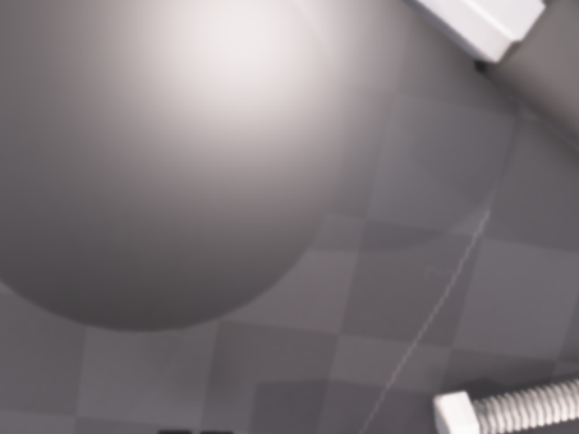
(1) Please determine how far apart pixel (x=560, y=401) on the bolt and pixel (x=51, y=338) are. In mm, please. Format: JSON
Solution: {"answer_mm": 79}
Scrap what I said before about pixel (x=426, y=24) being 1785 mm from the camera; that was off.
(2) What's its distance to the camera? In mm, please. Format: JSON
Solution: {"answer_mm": 93}
